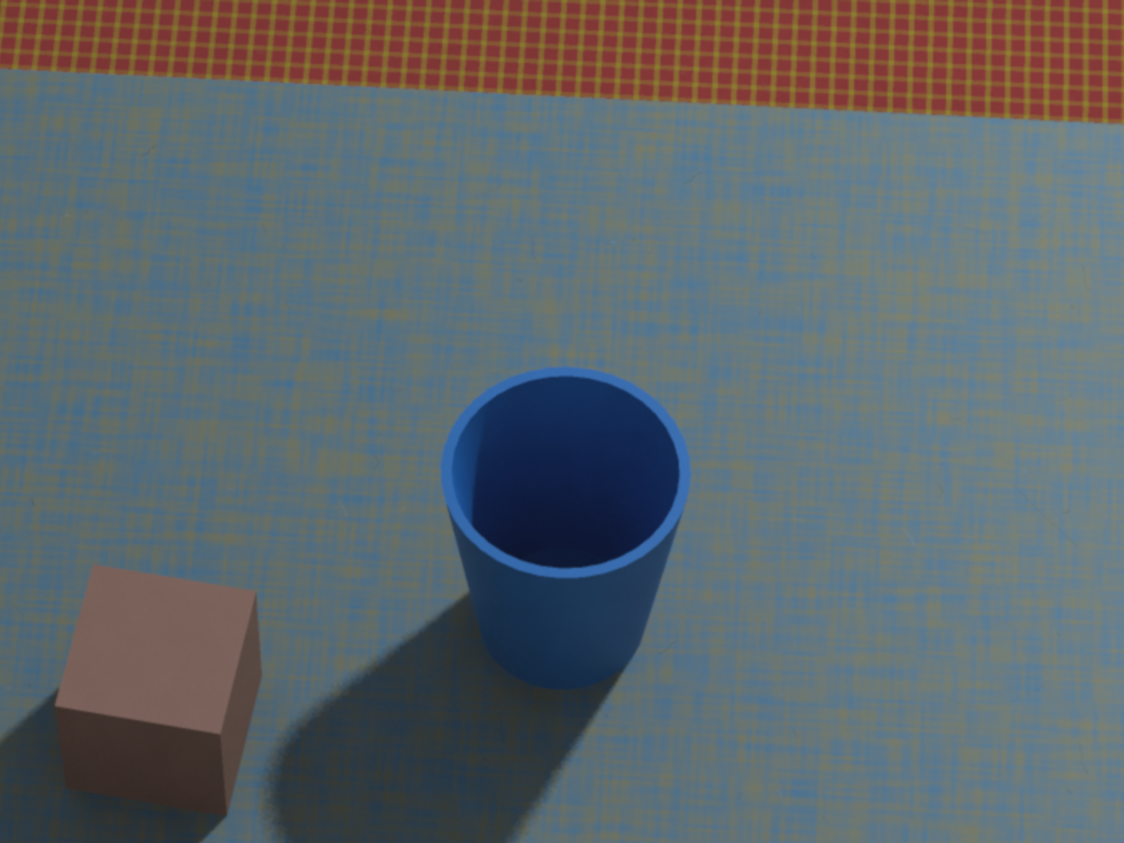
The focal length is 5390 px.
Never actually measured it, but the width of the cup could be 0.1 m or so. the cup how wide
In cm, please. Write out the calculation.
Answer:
Depth ≈ 144.5 cm
Edge pixels: (443, 488), (666, 559)
Size in pixels = sqrt((666 - 443)^2 + (559 - 488)^2) = 234 px
Physical size = depth * size in pixels / focal length = 144.5 * 234 / 5390 = 6.3 cm
